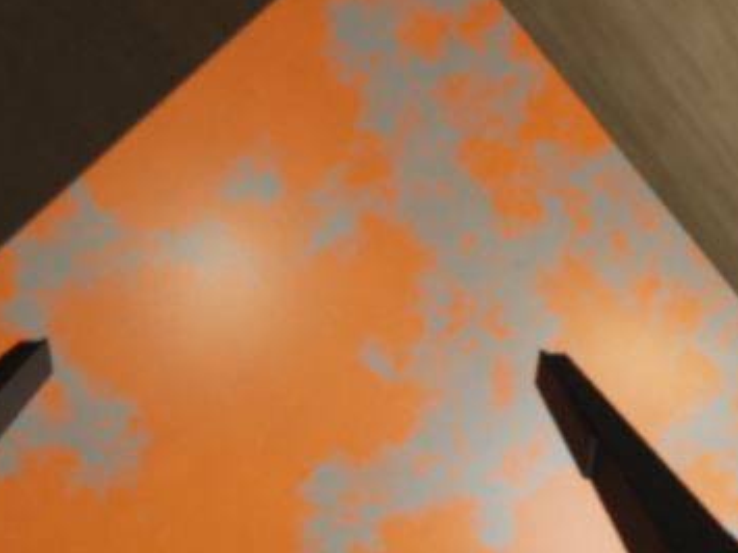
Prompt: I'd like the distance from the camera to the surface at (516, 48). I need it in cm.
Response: Approximately 31.4 centimetres

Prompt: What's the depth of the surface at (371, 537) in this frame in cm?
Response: Approximately 35.2 centimetres

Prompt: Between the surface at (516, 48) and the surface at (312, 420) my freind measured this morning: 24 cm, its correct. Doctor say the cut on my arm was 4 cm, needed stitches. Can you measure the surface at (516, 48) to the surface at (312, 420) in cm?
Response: 24 centimetres

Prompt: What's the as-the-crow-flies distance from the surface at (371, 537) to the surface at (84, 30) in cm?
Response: Approximately 81.6 centimetres

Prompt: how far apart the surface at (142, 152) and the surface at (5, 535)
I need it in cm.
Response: Approximately 20.5 centimetres

